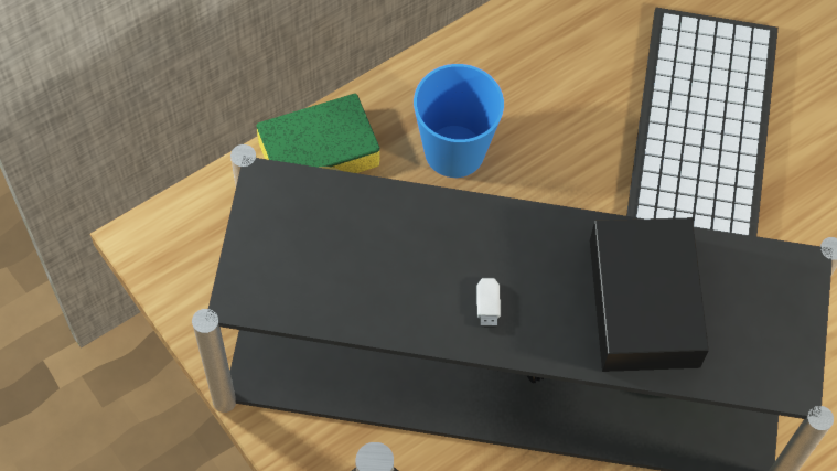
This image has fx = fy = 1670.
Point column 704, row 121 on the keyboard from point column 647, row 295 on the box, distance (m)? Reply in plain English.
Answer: I'd say 0.38 m.
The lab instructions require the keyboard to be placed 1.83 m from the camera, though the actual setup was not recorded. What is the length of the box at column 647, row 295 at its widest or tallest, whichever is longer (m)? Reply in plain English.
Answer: I'd say 0.13 m.
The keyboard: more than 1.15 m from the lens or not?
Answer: Yes
